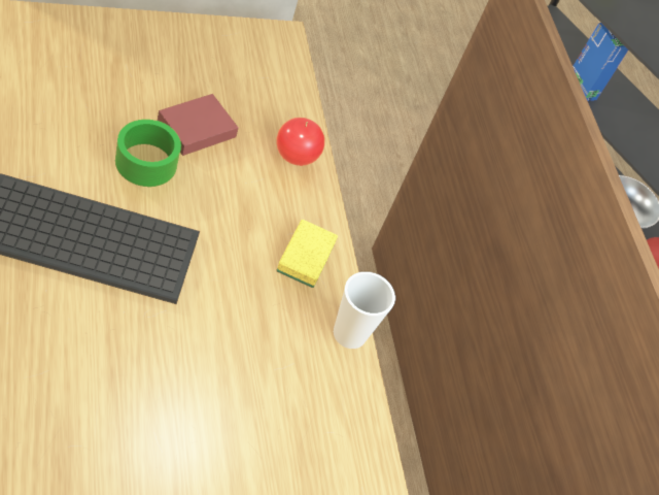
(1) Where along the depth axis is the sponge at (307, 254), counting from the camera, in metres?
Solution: 1.5
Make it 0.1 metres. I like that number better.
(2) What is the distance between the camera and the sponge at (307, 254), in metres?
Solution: 1.5
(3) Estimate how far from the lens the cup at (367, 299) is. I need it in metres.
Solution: 1.44
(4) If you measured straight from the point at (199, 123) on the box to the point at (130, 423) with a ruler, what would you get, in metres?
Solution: 0.52
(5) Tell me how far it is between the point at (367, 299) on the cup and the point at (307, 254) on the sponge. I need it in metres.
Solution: 0.12
